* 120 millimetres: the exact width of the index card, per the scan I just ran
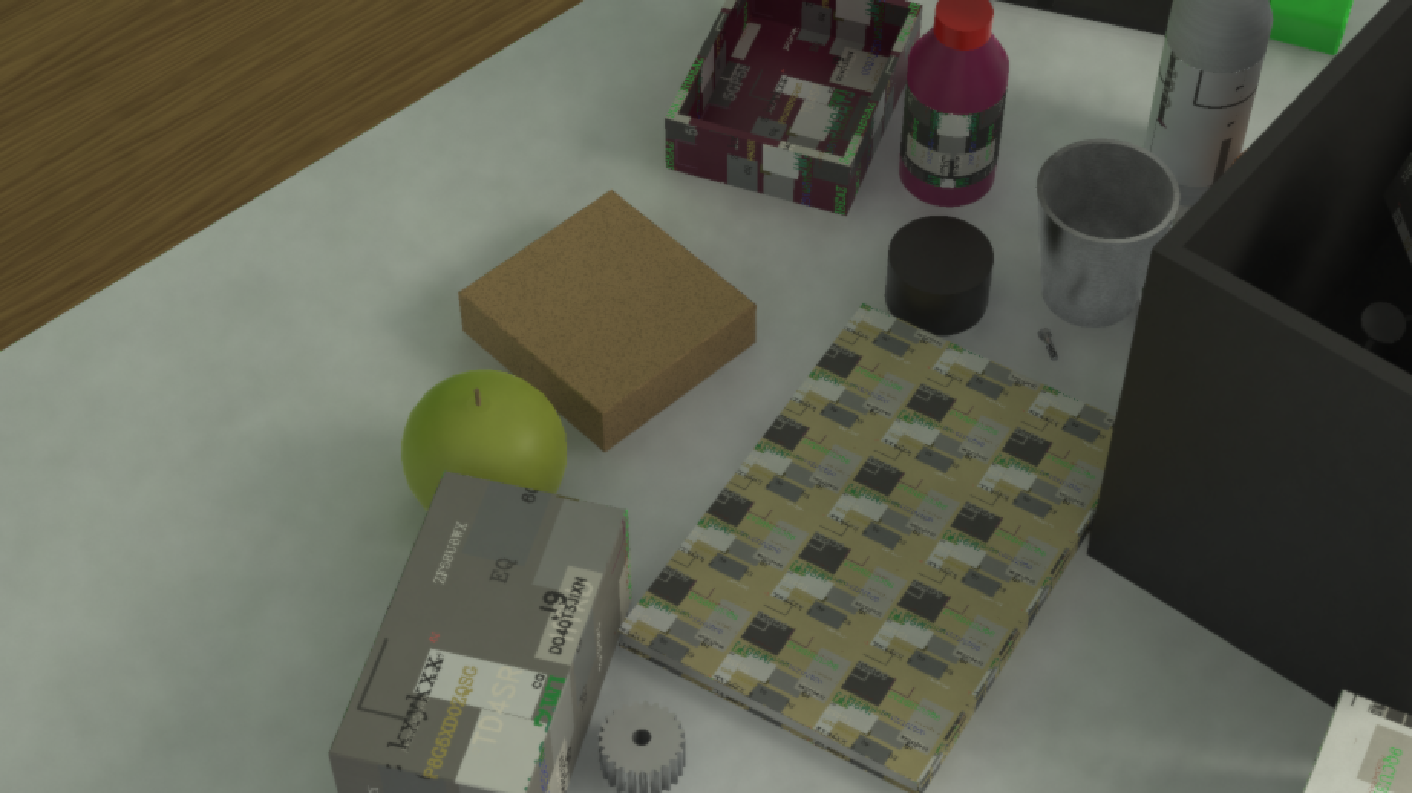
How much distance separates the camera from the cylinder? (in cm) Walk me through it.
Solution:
Real size ≈ 5.3 cm
Opposite edges: (888, 270), (990, 281)
Apparent size = √((990 - 888)² + (281 - 270)²) = 103 px
Focal length ≈ 2480 px
Depth = focal length × real size / apparent size = 2480 × 5.3 / 103 = 127.6 cm
